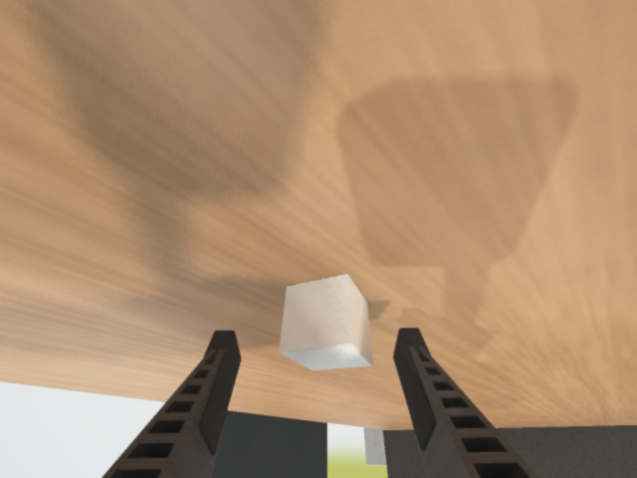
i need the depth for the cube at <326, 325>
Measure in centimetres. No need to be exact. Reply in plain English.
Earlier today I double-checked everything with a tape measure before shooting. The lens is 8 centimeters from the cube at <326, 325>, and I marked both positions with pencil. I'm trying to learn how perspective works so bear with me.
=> The depth of the cube at <326, 325> is 8 centimeters.
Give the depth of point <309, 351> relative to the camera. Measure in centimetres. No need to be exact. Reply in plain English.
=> The depth of point <309, 351> is 8 centimeters.
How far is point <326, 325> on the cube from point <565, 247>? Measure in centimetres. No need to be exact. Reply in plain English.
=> Taking depth into account, point <326, 325> on the cube and point <565, 247> are 7 centimeters apart.
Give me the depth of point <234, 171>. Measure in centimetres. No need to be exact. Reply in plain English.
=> Measured from the camera, point <234, 171> is 6 centimeters away.
